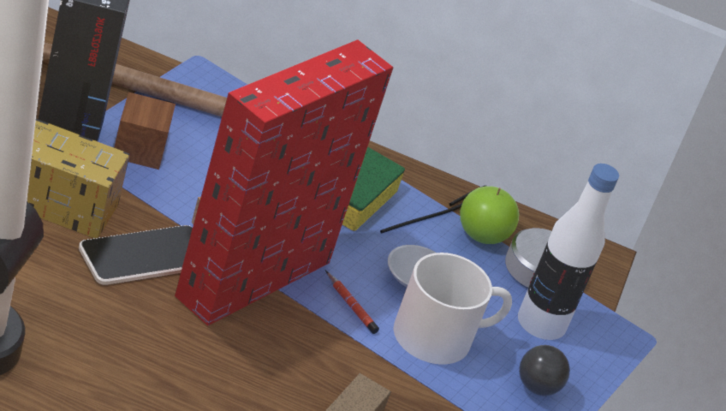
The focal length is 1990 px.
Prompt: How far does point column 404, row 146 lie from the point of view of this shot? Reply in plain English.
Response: The depth of point column 404, row 146 is 2.93 m.

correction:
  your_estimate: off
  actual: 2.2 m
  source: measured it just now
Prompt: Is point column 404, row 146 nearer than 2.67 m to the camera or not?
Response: Yes

